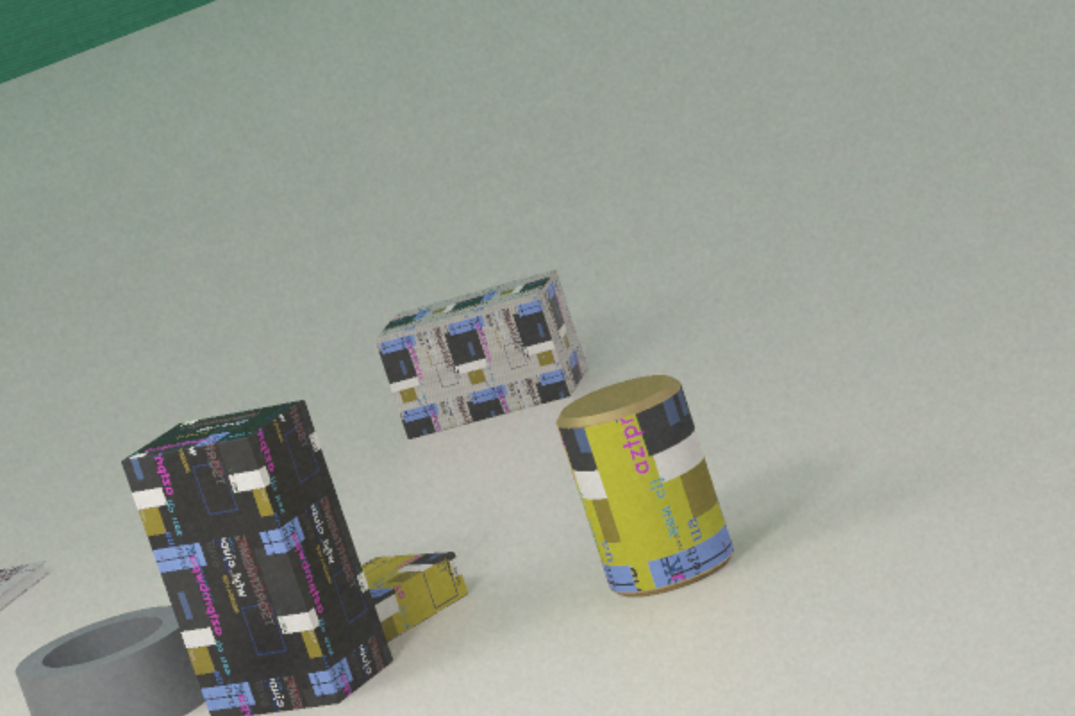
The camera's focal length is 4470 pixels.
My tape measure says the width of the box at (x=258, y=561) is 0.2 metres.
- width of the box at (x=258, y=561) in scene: 0.2 metres.
